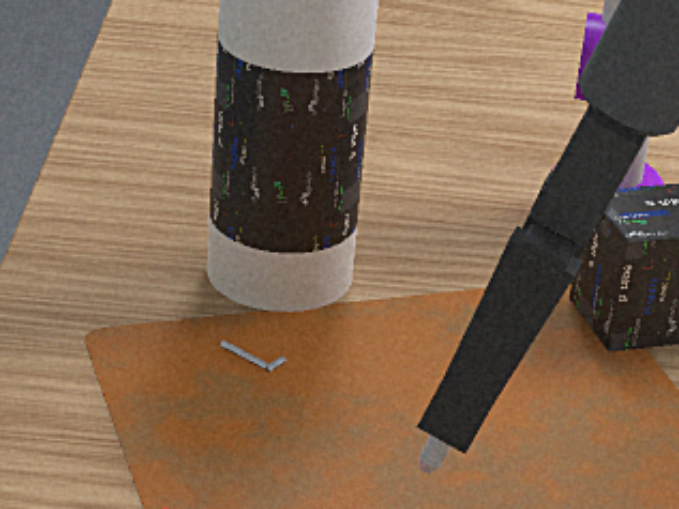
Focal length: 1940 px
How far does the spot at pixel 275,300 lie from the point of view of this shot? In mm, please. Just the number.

1133

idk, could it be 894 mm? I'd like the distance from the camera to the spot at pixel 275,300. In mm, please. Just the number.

1133

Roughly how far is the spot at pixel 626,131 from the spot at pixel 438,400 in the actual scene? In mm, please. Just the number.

146

